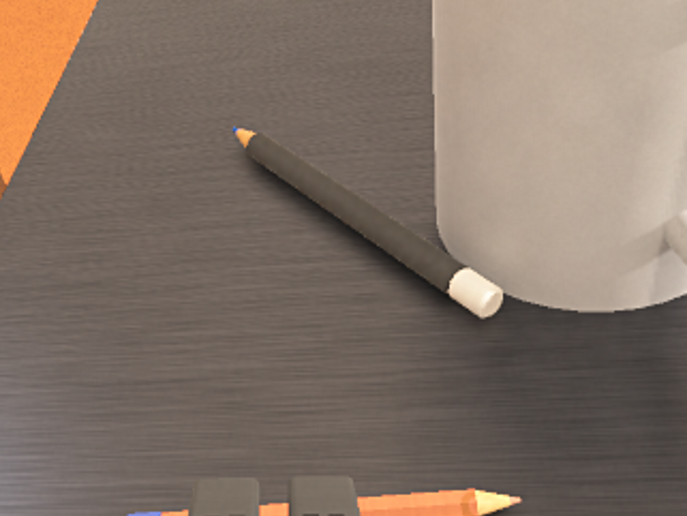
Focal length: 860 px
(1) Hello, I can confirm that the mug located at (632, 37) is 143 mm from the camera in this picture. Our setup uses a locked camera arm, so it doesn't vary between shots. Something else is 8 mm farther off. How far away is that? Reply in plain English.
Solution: That would be 151 mm.
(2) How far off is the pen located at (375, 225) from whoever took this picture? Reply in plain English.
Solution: It's 200 mm away.
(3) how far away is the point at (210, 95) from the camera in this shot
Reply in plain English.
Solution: 267 mm from the camera.
